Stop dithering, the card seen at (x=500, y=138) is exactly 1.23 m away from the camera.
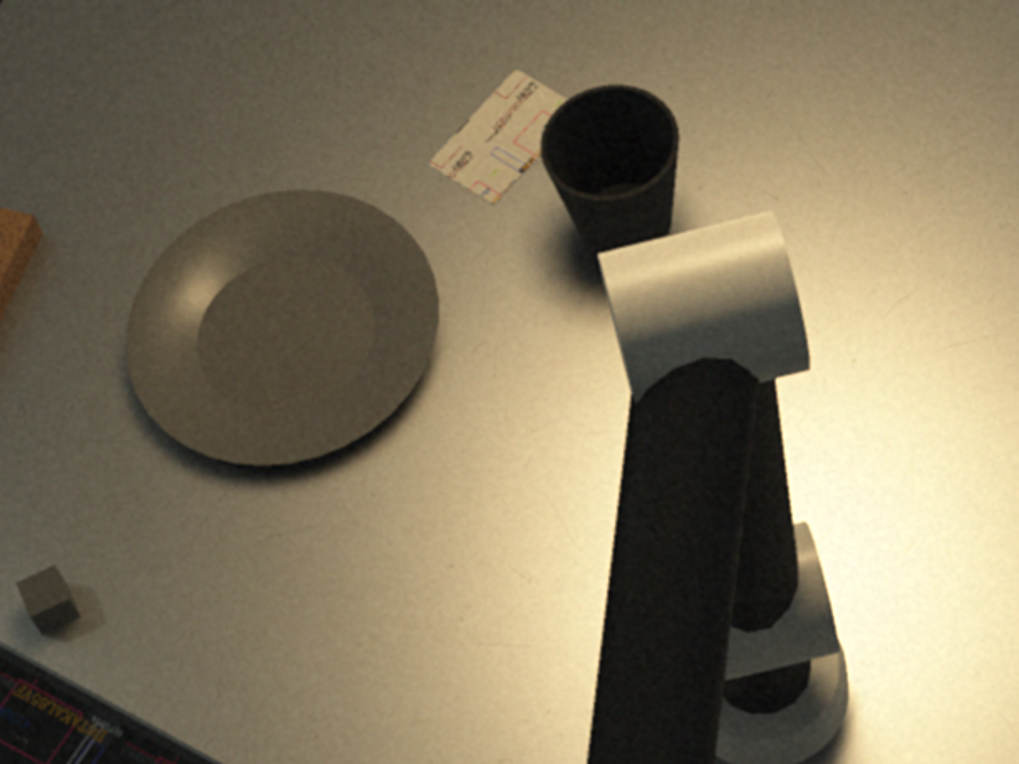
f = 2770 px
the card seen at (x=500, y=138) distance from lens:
1.23 m.
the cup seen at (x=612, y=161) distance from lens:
1.19 m.
